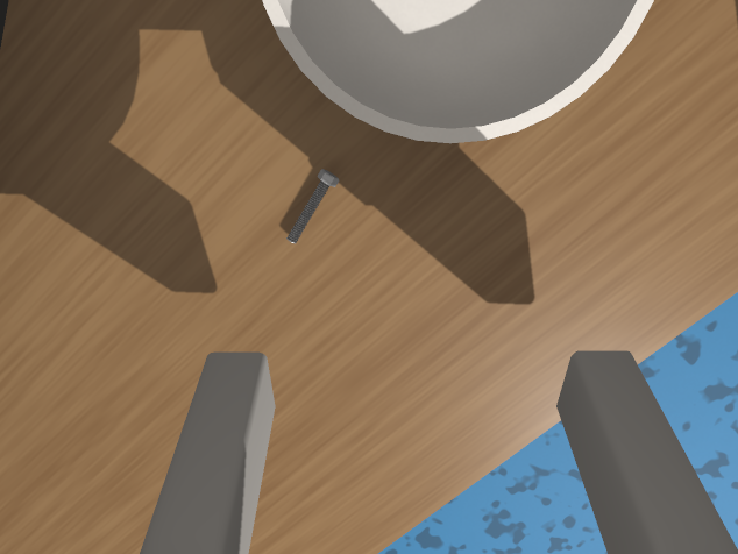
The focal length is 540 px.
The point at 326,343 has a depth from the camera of 15.4 cm.
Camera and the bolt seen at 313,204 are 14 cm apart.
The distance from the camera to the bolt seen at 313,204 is 14 cm.
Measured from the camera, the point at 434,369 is 15.5 cm away.
